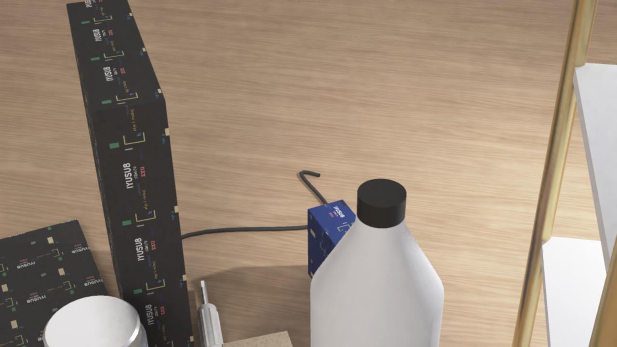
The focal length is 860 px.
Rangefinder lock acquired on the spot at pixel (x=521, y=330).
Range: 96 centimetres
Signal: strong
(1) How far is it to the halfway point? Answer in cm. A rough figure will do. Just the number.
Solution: 48
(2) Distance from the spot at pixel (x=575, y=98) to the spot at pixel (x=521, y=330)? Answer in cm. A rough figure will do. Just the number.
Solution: 30
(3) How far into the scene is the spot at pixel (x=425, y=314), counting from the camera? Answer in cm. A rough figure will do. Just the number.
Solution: 68
